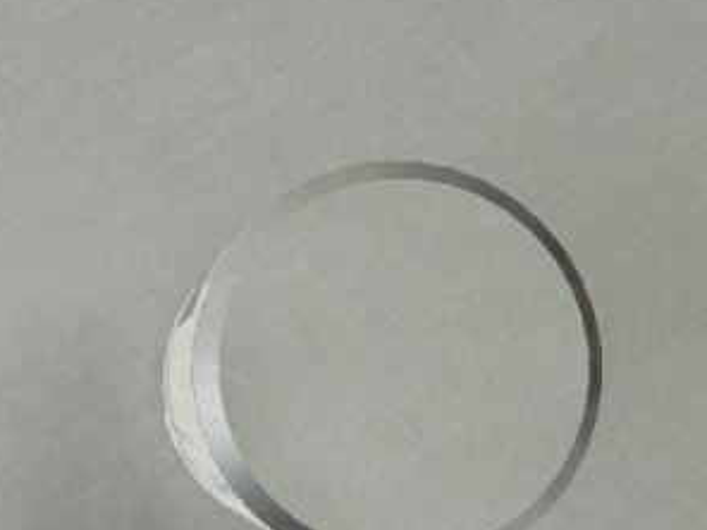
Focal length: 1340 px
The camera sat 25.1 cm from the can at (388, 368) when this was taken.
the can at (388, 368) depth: 25.1 cm
